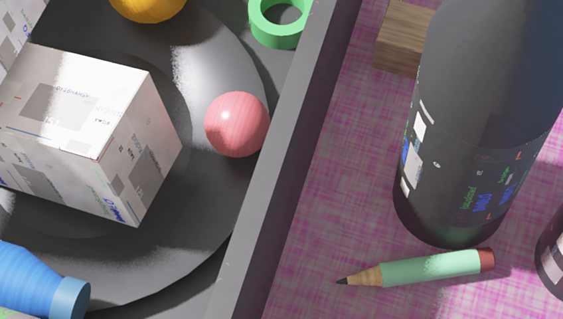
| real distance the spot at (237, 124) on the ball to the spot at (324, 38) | 8.5 centimetres. |
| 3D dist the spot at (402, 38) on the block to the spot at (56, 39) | 24.5 centimetres. |
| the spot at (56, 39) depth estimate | 66.3 centimetres. |
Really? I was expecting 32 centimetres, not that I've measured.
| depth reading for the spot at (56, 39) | 66.3 centimetres. |
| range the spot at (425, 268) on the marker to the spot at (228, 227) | 12.7 centimetres. |
